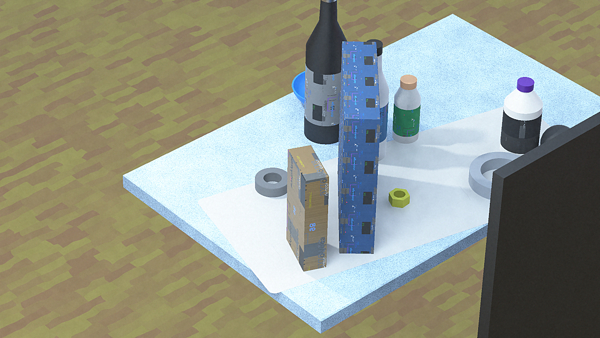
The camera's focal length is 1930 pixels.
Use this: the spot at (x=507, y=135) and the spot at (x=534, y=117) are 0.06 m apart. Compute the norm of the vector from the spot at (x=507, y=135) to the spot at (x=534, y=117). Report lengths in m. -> 0.06 m
